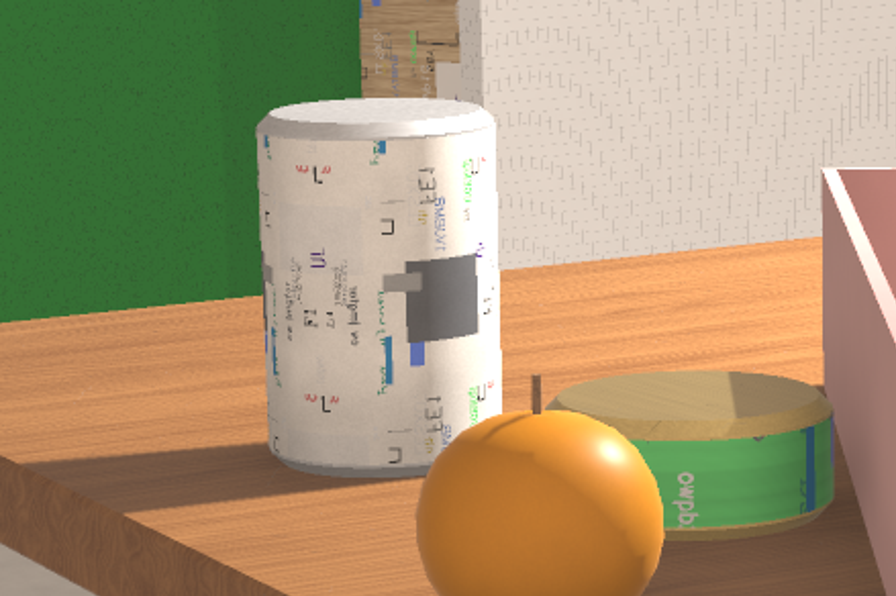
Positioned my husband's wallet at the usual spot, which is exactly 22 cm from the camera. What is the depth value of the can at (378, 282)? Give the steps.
Actual size ≈ 12.0 cm
Edges: (375, 98), (384, 475)
Apparent size = sqrt((384 - 375)^2 + (475 - 98)^2) = 377 px
Focal length ≈ 3800 px
Depth = focal length * actual size / apparent size = 3800 * 12.0 / 377 = 121.0 cm
